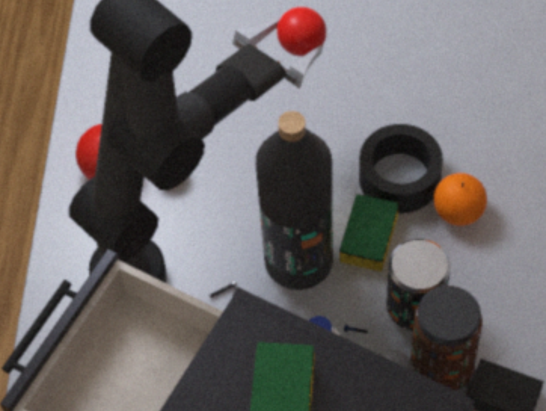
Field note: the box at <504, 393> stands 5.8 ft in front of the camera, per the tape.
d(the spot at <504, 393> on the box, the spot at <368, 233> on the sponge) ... 0.9 ft
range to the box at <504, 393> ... 5.8 ft
